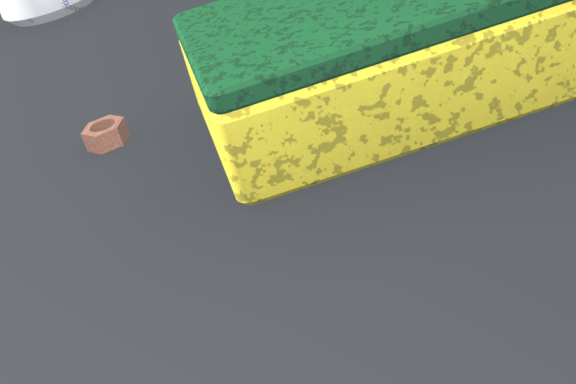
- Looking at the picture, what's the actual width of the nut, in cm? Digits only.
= 1.5
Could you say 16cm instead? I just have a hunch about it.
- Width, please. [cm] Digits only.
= 1.5
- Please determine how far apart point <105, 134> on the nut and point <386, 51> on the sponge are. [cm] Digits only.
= 9.5
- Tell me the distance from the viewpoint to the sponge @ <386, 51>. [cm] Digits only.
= 15.4
